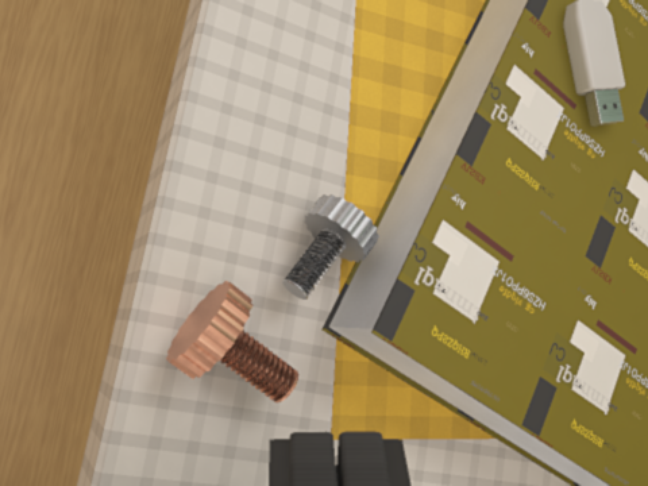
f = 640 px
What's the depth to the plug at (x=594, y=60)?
9.1 inches

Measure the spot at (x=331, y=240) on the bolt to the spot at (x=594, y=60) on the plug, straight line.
4.5 inches

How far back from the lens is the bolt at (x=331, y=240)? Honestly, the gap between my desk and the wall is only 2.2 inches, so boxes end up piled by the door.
8.1 inches

